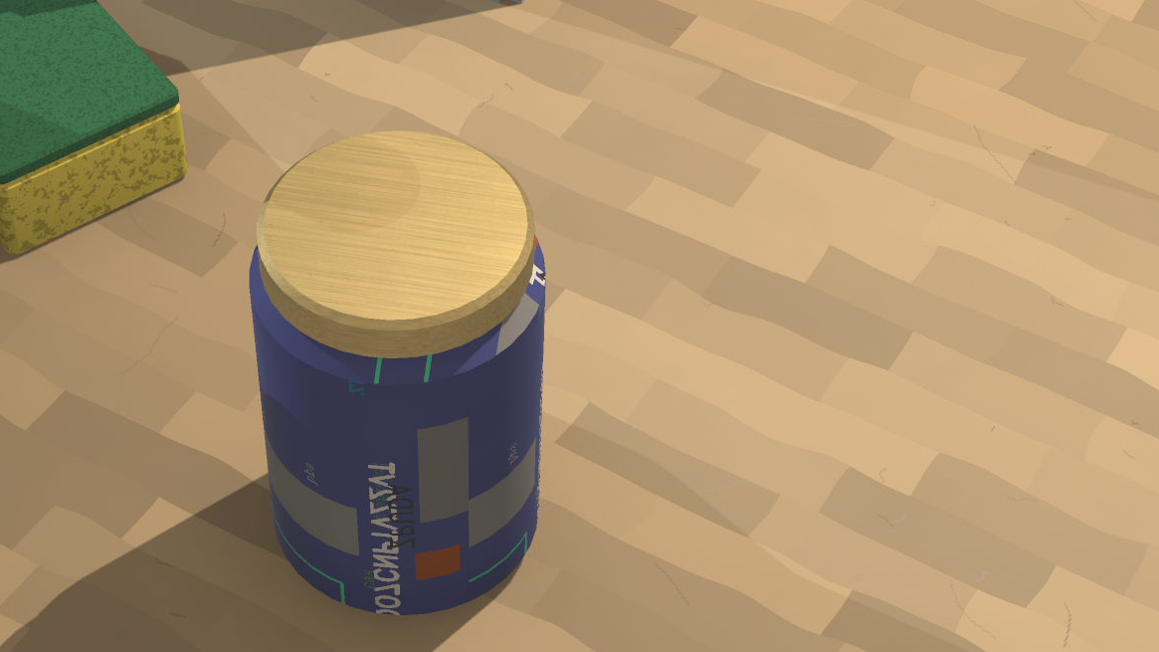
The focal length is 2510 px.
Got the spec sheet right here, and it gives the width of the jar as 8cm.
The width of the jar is 8cm.
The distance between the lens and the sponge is 85cm.
